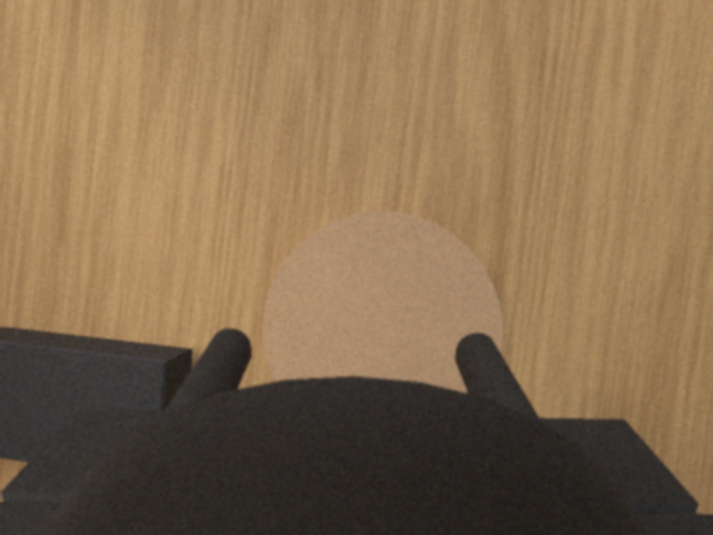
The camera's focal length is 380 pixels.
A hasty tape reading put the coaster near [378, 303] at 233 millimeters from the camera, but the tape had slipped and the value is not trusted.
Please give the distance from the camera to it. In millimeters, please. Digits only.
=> 153
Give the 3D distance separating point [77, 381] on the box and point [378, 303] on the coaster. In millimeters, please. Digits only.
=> 118
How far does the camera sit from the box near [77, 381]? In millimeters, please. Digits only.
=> 142
